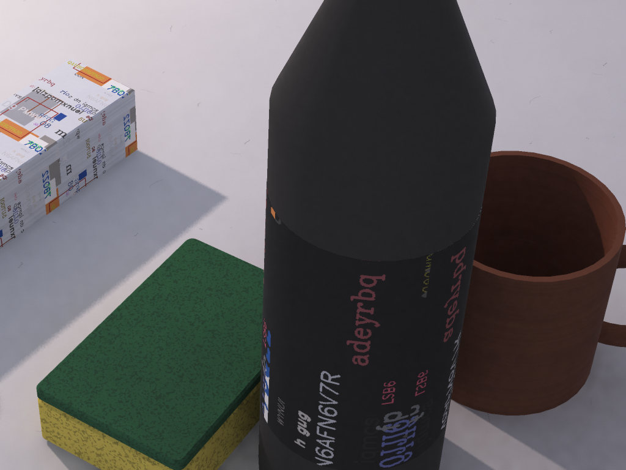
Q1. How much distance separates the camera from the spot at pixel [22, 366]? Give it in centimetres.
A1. 63.7 centimetres

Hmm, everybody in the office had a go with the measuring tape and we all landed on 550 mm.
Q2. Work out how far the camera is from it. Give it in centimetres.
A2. 55 centimetres

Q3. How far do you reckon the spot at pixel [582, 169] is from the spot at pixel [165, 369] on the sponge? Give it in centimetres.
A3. 17.3 centimetres

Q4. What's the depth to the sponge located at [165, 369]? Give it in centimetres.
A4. 51.5 centimetres

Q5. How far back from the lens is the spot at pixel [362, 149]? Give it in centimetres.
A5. 38.9 centimetres

